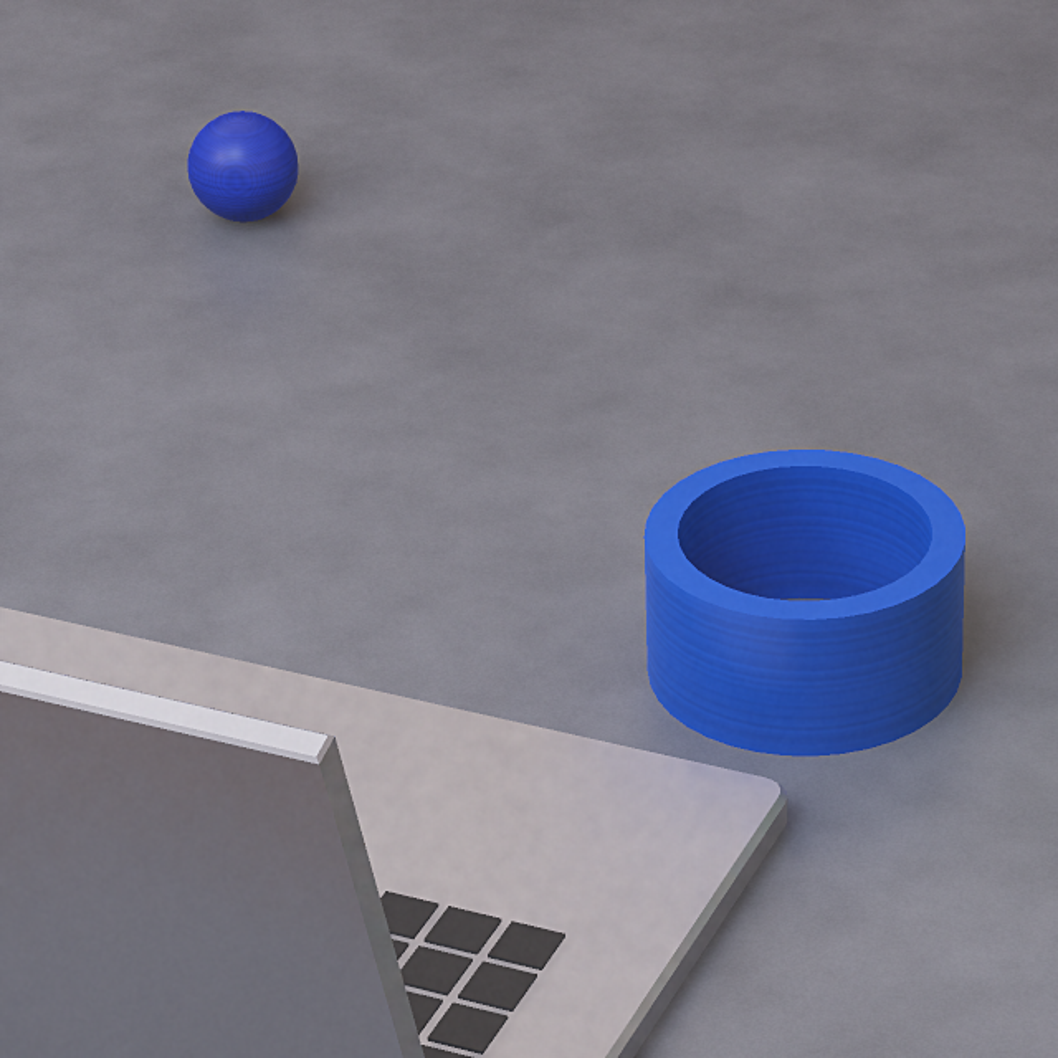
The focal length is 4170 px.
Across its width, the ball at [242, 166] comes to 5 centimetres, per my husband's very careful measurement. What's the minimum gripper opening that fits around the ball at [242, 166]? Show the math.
Actual size = 5.0 cm (your figure)
Answer: 5.0 cm
